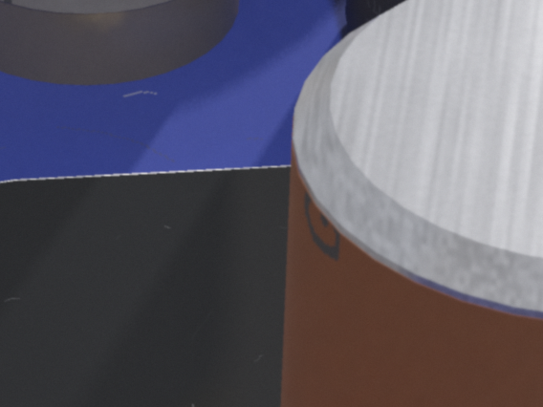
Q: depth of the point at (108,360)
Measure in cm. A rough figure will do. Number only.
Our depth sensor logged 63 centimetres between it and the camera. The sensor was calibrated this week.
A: 63
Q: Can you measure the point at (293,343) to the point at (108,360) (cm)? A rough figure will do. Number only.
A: 16
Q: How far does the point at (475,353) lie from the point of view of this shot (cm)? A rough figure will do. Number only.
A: 44
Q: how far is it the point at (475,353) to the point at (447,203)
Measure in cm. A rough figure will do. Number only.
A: 2
